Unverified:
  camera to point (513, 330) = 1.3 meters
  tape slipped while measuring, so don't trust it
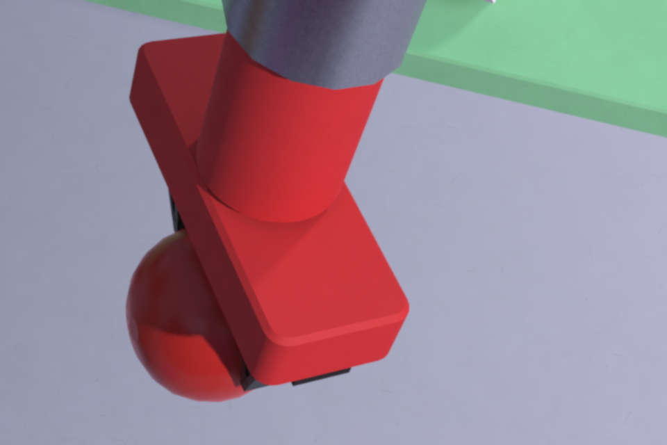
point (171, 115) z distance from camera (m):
0.461
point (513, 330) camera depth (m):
1.794
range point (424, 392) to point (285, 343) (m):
1.35
